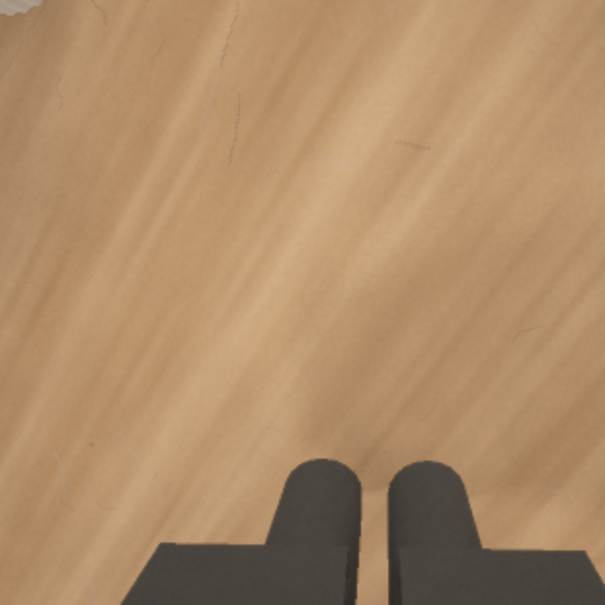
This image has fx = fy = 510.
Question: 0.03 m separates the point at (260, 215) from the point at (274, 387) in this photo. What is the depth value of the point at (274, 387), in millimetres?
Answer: Roughly 94 millimetres.

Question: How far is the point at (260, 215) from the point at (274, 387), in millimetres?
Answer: 30 millimetres.

